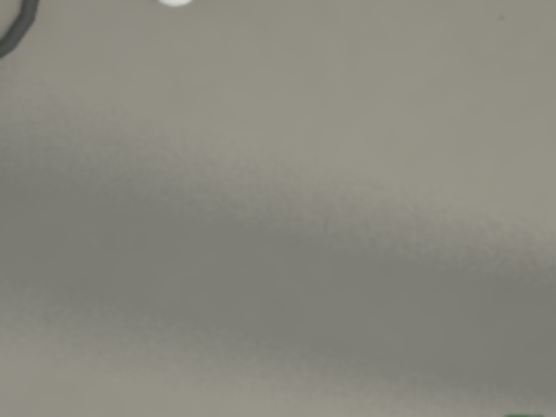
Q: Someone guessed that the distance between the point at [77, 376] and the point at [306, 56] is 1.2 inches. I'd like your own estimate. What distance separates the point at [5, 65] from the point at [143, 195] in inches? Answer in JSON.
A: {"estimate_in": 3.3}
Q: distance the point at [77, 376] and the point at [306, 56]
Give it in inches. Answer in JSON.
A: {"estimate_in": 8}
